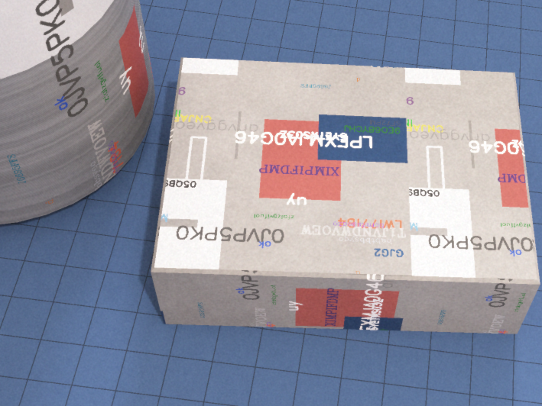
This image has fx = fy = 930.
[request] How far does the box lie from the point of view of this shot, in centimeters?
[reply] About 22 cm
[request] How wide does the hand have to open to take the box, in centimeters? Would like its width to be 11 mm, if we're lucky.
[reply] About 8.7 cm
